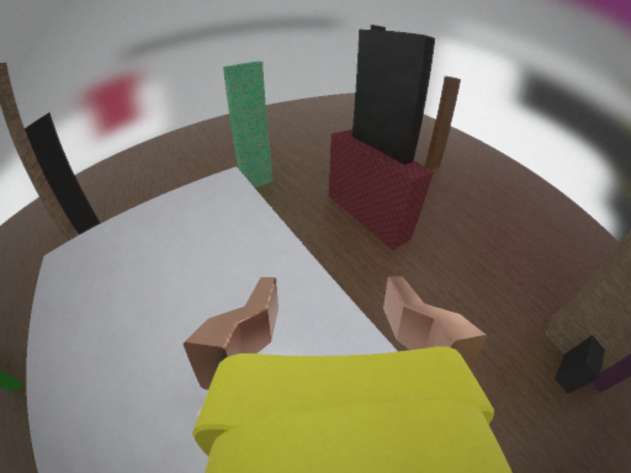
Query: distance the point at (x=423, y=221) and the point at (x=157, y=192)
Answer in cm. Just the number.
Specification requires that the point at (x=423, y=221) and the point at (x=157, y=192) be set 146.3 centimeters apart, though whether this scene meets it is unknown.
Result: 251.8
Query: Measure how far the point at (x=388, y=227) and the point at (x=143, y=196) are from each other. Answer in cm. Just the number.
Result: 235.1
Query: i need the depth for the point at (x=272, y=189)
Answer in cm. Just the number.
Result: 215
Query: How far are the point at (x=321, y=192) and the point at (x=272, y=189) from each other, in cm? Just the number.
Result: 42.6
